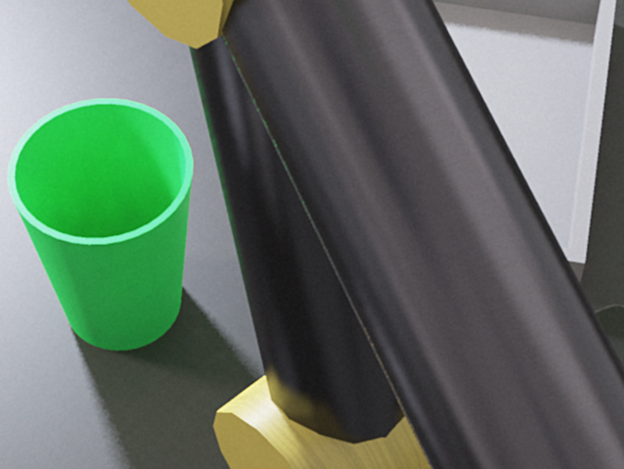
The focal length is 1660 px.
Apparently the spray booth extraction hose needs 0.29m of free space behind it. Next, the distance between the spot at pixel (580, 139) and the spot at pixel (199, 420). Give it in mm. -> Straight line: 270mm.
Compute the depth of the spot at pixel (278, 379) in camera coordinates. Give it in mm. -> Estimated at 613mm.
